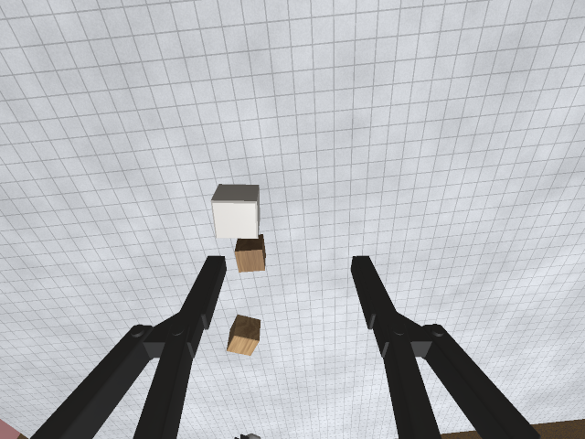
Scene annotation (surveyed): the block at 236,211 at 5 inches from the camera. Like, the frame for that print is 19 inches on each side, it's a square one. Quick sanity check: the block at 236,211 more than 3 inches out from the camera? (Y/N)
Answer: Y.
